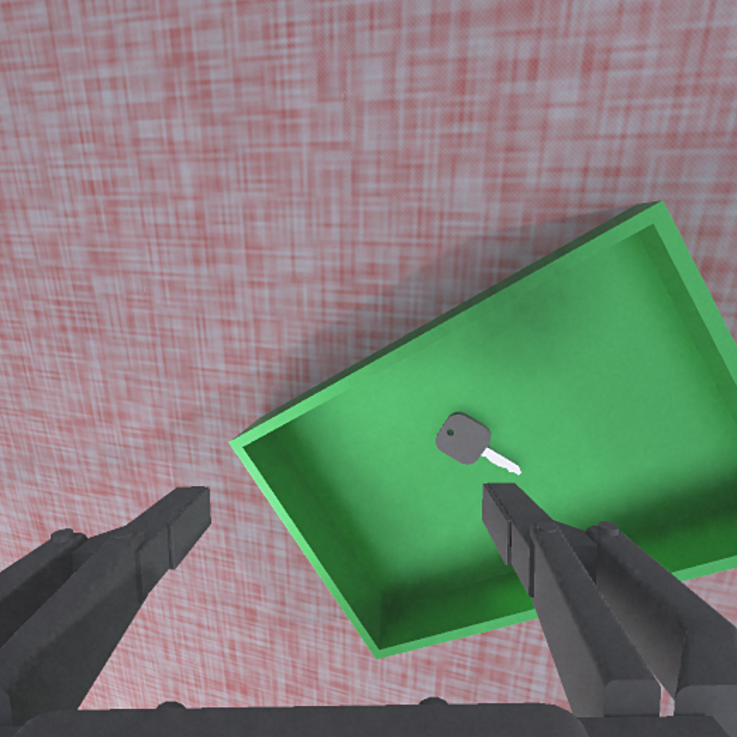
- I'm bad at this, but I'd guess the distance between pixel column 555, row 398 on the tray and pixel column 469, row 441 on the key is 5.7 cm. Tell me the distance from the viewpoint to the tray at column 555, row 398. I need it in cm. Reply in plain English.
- The distance from the camera to the tray at column 555, row 398 is 22.4 cm.
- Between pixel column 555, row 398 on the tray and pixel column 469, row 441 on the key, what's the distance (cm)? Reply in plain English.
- Between pixel column 555, row 398 on the tray and pixel column 469, row 441 on the key, the distance is 4.9 cm.
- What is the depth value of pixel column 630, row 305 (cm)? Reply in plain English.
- Along the camera's viewing axis, pixel column 630, row 305 is 20.2 cm out.
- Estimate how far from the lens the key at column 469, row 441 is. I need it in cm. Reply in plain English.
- In camera coordinates, the key at column 469, row 441 has a depth of 24.1 cm.
